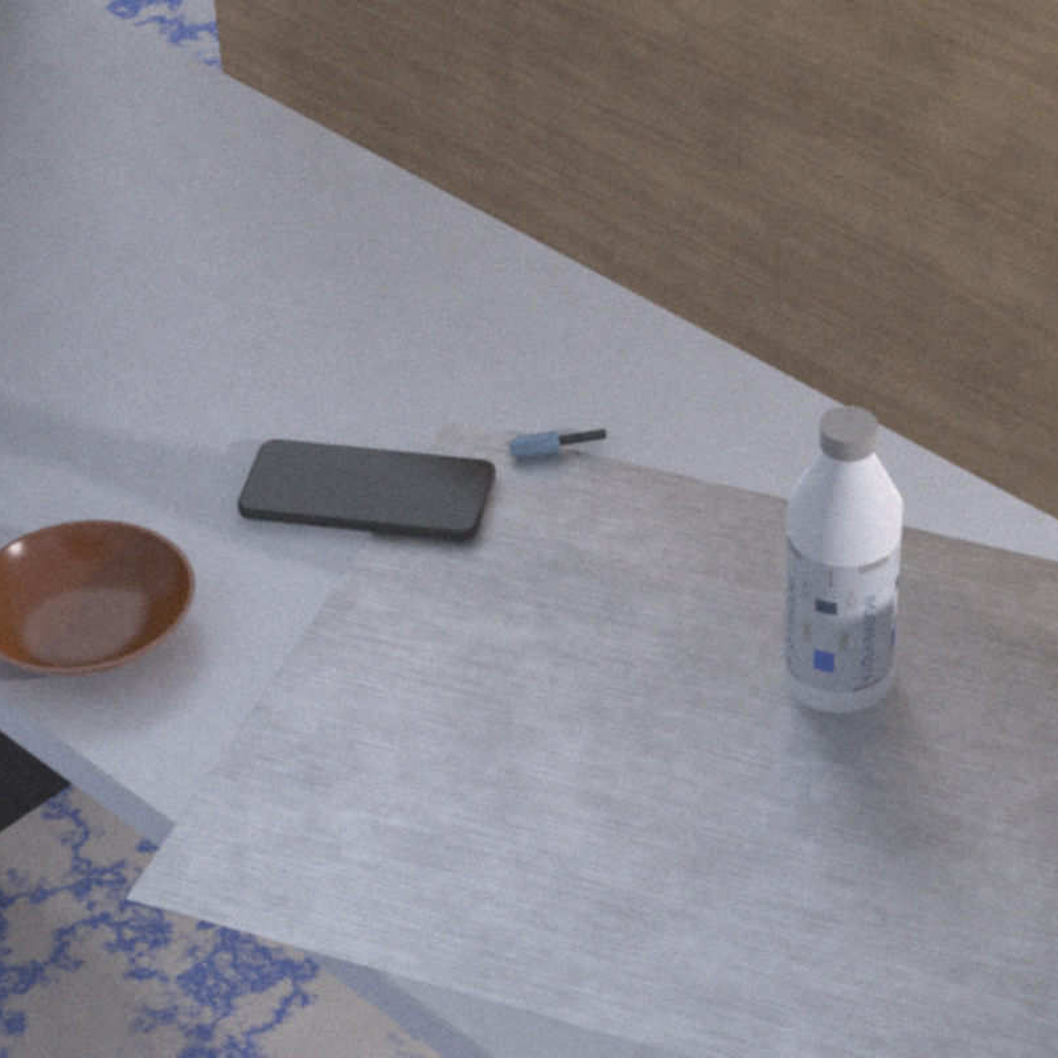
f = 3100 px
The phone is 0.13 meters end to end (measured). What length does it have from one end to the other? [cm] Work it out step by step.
Actual size ≈ 13.0 cm (given)
No estimate is needed, so the answer is 13.0 cm.
